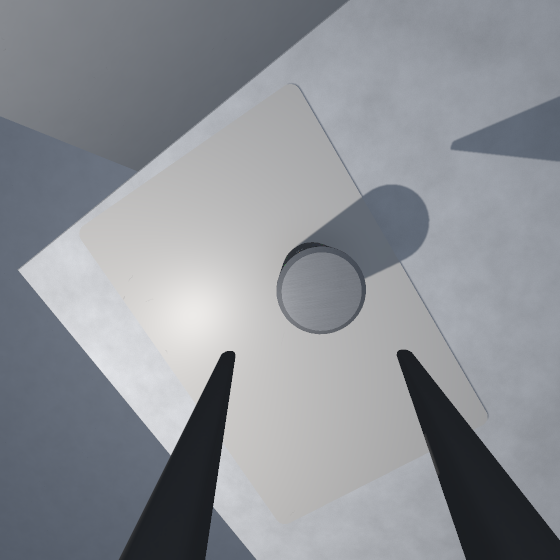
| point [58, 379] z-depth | 1181 mm |
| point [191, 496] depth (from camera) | 70 mm |
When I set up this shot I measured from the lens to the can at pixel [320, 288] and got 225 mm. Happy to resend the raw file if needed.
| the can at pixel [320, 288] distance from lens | 225 mm |
